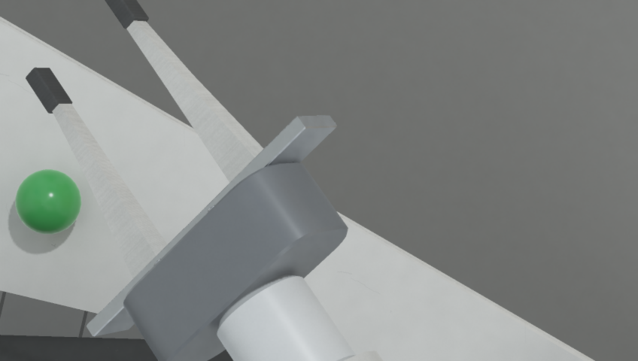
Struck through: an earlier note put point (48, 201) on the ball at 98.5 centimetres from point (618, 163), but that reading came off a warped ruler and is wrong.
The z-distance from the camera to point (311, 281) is 100.3 centimetres.
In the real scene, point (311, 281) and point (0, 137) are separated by 21.3 centimetres, point to point.
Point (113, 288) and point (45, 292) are 4.3 centimetres apart.
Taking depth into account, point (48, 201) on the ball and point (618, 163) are 89.6 centimetres apart.
